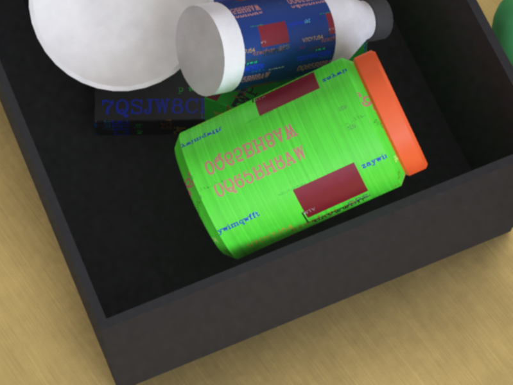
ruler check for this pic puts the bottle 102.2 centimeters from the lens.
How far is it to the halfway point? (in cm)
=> 51.1 centimeters
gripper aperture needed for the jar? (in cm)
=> 8.6 centimeters
